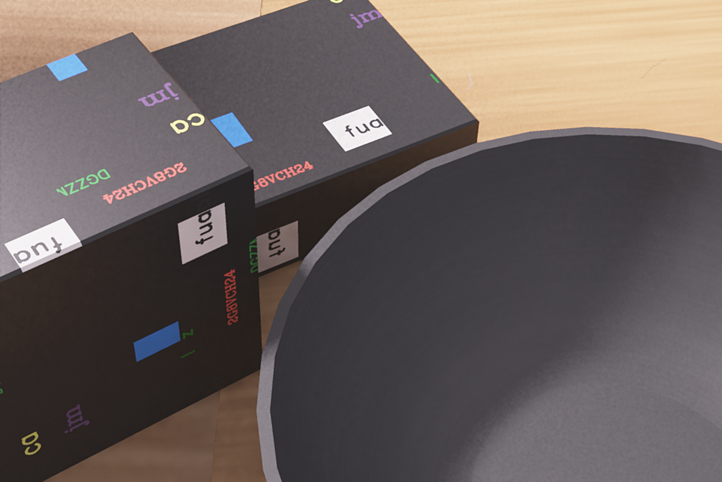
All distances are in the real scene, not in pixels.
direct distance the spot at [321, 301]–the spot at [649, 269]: 9.8cm
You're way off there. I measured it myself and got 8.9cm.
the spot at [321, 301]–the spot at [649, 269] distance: 8.9cm
